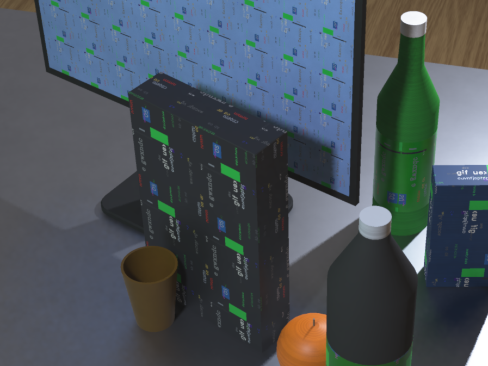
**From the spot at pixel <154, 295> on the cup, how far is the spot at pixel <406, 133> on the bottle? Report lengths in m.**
Around 0.36 meters.

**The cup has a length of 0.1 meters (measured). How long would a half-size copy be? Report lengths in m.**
0.05 meters.

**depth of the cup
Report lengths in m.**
Around 1.39 meters.

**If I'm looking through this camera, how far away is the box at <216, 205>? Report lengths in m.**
Around 1.31 meters.

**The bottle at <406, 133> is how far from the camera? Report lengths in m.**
Around 1.44 meters.

